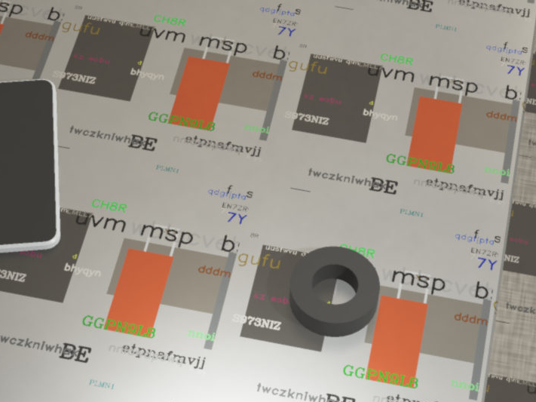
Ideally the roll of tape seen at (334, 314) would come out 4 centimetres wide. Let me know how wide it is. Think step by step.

Distance ≈ 99.6 cm
Edge pixels: (289, 287), (378, 295)
Span in the image = √((378 − 289)² + (295 − 287)²) = 89 px
Focal length ≈ 1470 px
Actual span = distance × span in the image ÷ focal length = 99.6 × 89 ÷ 1470 = 6.0 cm
